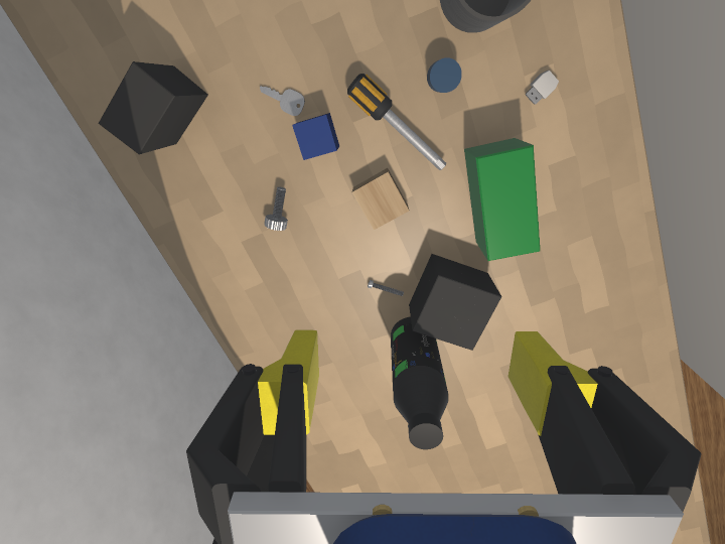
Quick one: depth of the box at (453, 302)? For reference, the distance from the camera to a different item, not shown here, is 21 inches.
About 17.1 inches.
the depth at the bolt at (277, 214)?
About 17.8 inches.
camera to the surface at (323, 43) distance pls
About 15.8 inches.
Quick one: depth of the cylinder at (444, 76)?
About 15.1 inches.
